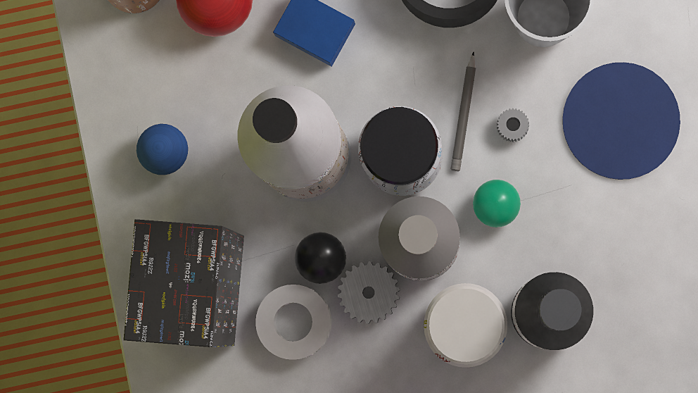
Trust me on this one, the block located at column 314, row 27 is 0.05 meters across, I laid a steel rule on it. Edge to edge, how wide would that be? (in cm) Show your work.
Real size = 5.0 cm (your figure)
Answer: 5.0 cm
